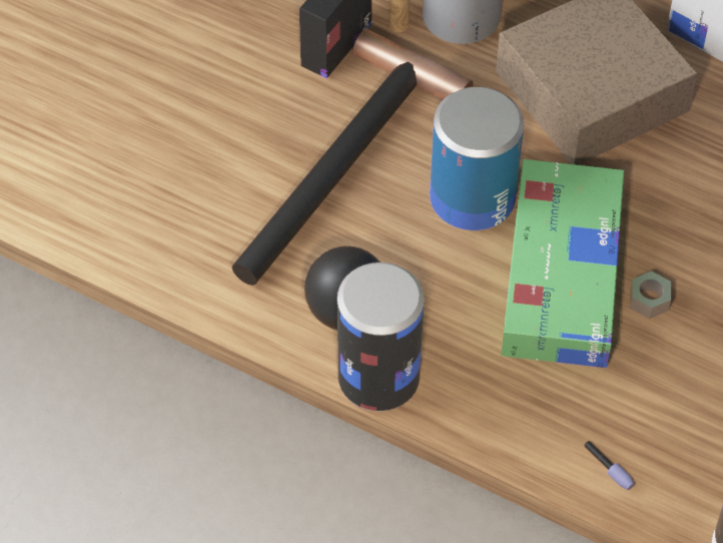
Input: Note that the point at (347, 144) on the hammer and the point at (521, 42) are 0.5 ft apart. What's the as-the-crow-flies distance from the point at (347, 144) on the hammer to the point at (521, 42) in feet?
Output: 0.5
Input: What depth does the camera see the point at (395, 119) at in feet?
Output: 5
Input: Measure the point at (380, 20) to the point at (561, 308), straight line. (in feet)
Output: 1
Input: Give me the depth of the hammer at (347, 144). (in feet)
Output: 4.8
